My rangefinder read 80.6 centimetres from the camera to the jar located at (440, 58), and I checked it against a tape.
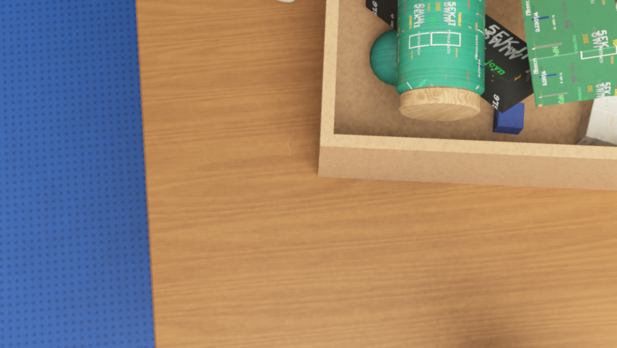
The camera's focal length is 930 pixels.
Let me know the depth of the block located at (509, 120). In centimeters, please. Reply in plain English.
That's 93.2 centimetres.
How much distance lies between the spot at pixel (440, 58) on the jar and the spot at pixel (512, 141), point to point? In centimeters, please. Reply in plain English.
I get 18.8 centimetres.
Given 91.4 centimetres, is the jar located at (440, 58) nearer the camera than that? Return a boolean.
true
